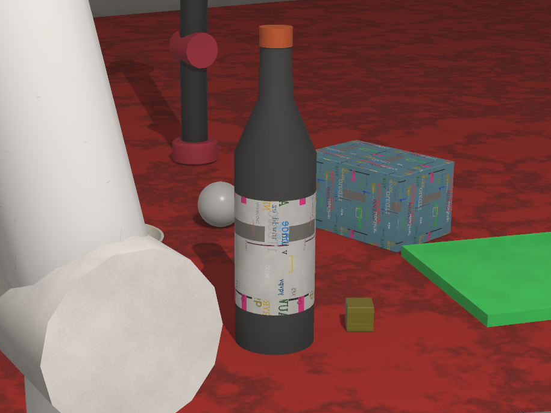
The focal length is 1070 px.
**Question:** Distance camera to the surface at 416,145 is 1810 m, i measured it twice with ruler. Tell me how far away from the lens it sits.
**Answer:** I think there's been a mix-up: it looks like 1810 millimeters, not 1810 m.

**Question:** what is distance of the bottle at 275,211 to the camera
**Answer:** It's about 961 millimeters away.

